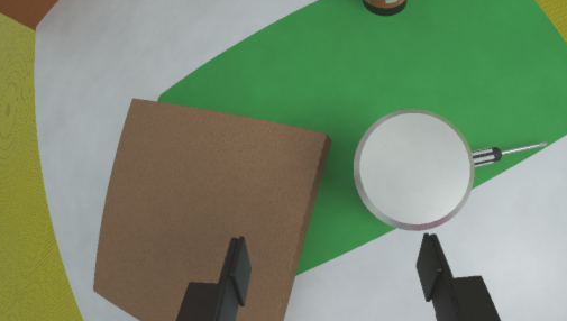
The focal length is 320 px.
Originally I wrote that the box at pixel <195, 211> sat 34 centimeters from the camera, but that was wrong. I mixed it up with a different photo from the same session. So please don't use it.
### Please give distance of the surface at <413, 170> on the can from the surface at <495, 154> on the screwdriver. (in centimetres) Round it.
The distance is about 13 centimeters.

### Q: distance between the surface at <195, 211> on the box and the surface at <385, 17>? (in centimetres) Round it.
Roughly 28 centimeters in a straight line.

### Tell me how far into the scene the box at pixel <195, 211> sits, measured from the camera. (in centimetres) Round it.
Maybe 30 centimeters.

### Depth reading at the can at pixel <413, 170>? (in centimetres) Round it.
The camera is 17 centimeters from the can at pixel <413, 170>.

